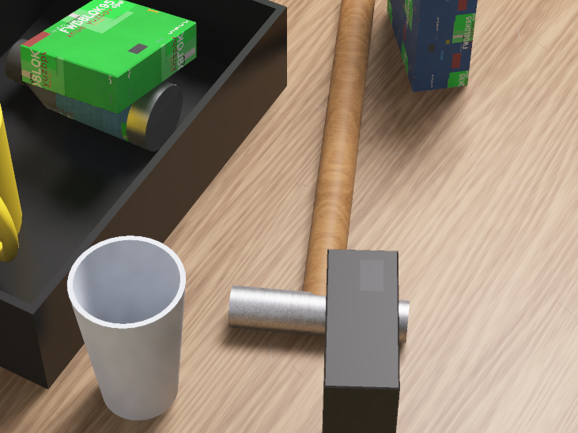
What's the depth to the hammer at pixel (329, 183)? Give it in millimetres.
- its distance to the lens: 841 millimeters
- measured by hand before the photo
841 millimeters
